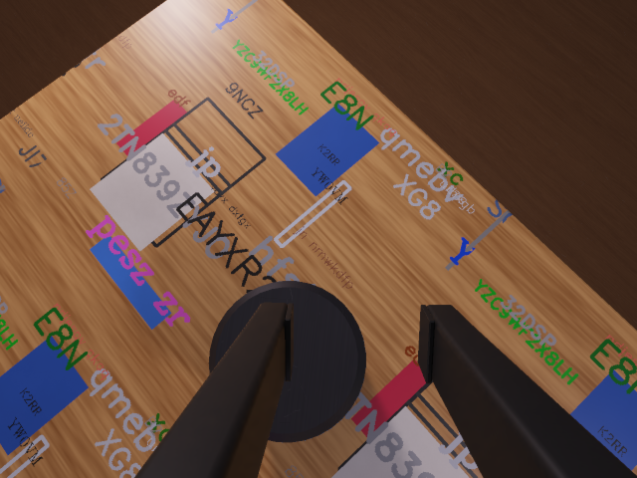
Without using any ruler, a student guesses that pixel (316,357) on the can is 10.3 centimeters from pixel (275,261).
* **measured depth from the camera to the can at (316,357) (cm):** 23.8
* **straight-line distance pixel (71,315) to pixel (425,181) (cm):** 26.8
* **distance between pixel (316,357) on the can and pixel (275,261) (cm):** 13.6
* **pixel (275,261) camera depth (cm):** 36.6
